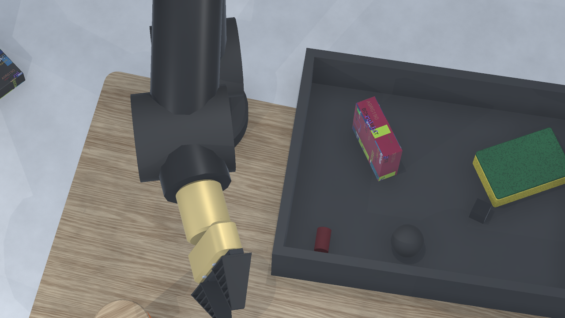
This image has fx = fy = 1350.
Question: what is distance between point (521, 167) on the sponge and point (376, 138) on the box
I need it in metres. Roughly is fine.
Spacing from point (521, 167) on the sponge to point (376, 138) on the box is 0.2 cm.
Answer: 0.2 cm can't be right. It looks like about 0.2 m.

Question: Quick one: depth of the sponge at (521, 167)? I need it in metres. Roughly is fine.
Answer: ~1.8 m

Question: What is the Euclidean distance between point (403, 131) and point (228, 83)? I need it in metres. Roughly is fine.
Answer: ~0.3 m

